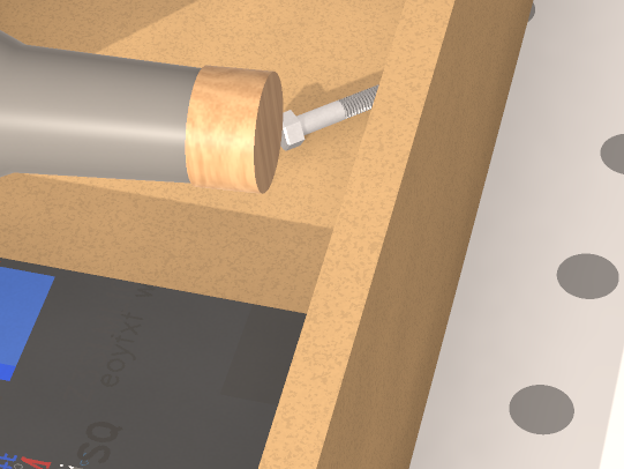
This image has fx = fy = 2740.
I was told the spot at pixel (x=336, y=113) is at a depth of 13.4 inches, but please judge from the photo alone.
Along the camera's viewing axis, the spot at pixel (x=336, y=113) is 30.3 inches out.
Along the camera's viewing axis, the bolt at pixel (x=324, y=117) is 30.3 inches out.
